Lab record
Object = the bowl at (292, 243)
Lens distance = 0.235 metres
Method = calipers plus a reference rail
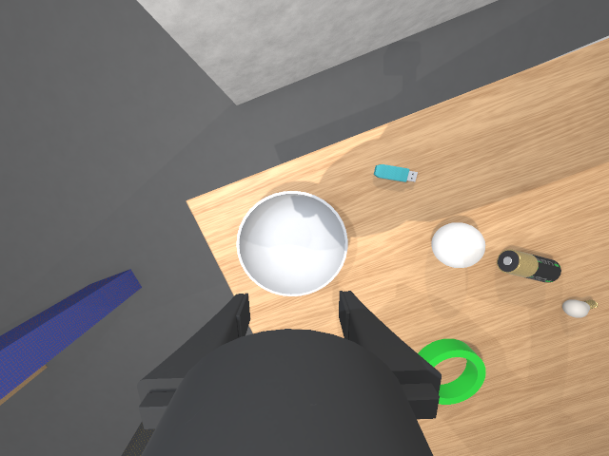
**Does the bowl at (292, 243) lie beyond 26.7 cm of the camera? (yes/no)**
no

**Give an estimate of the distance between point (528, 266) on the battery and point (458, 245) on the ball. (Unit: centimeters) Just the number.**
8.7

